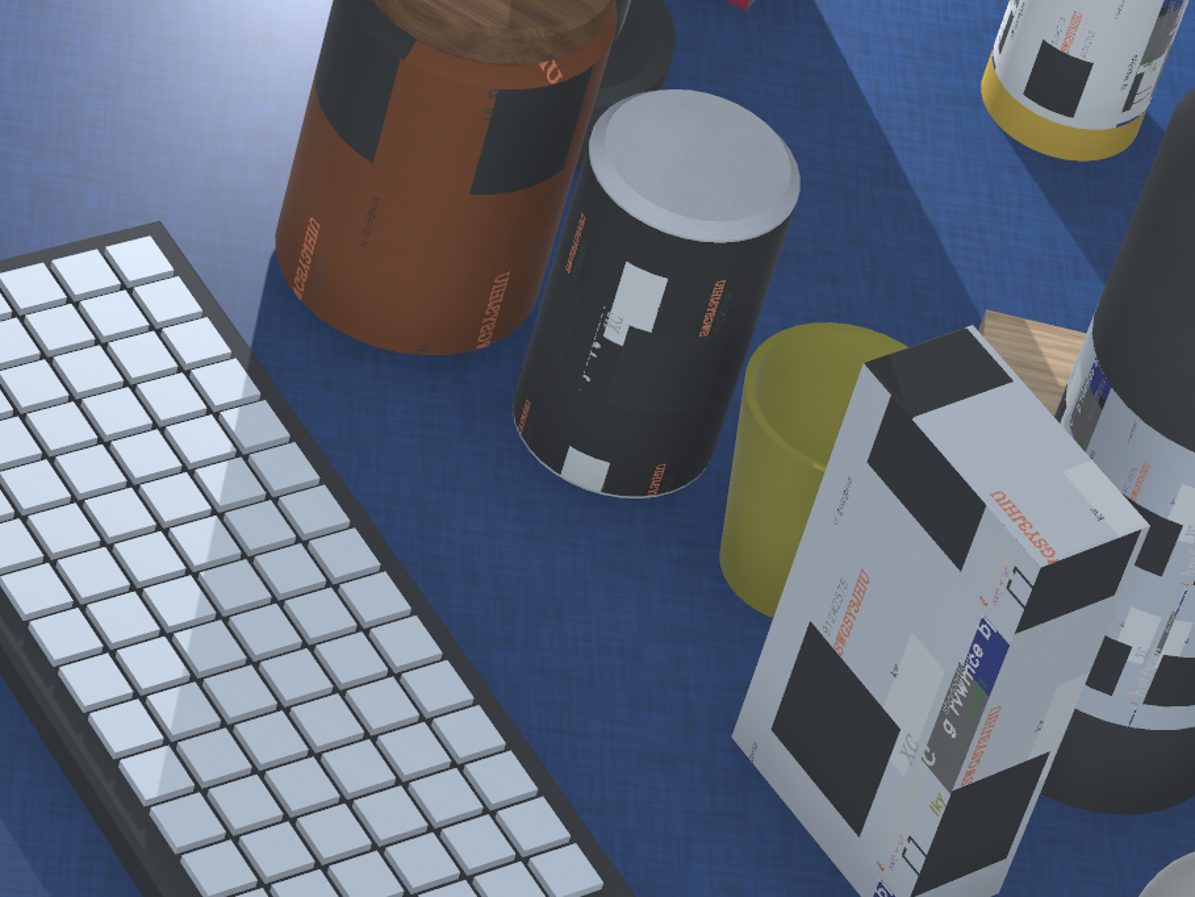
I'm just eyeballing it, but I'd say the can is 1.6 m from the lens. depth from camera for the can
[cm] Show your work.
Real span ≈ 6.5 cm
Edges: (552, 263), (756, 324)
Apparent span = √((756 − 552)² + (324 − 263)²) = 213 px
Focal length ≈ 5700 px
Distance from the camera = focal length × real span ÷ apparent span = 5700 × 6.5 ÷ 213 = 173.9 cm
